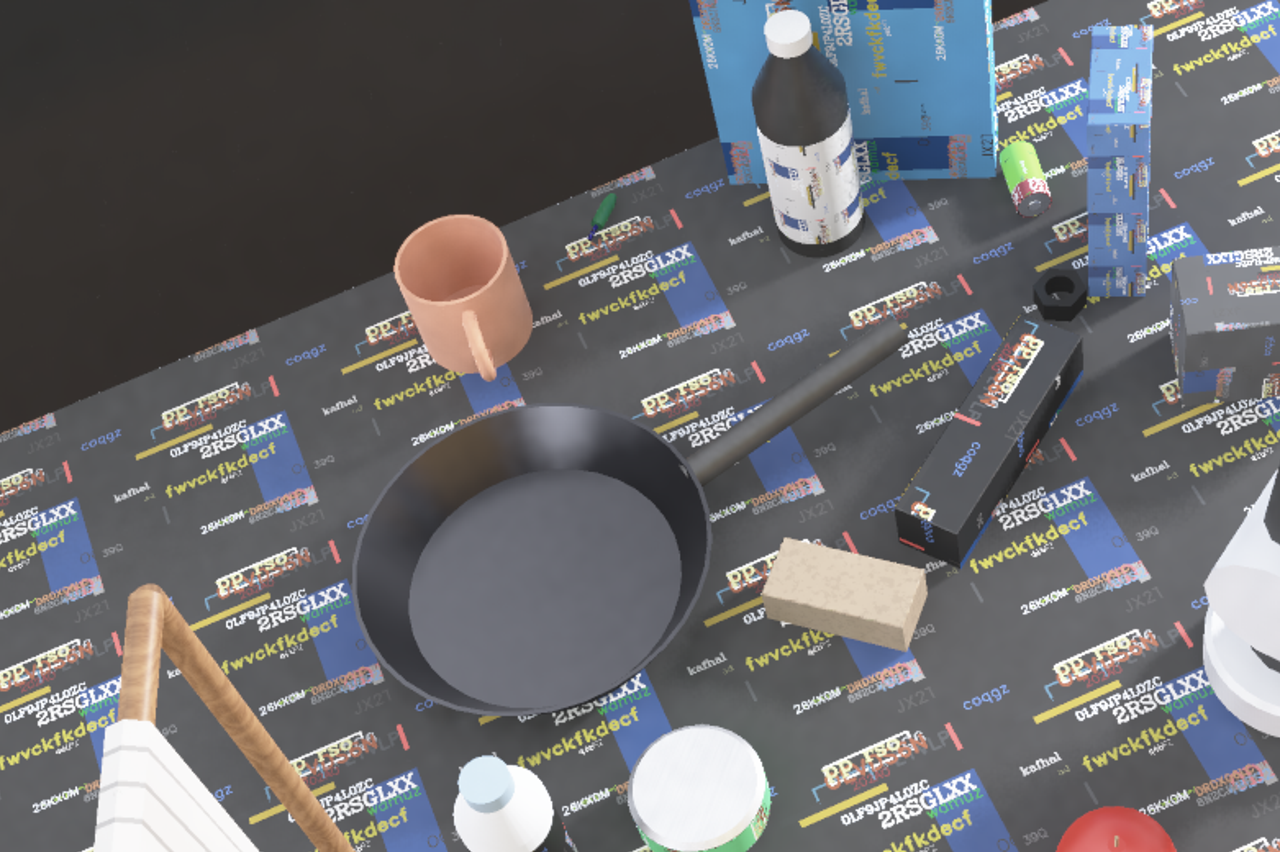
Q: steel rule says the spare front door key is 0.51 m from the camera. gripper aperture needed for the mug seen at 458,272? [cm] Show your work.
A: Depth ~ 148.1 cm
Endpoints: (415, 320), (516, 277)
Span in the image = sqrt((516 - 415)**2 + (320 - 277)**2) = 110 px
Focal length ~ 2140 px
Real span = depth * span in the image / focal length = 148.1 * 110 / 2140 = 7.6 cm
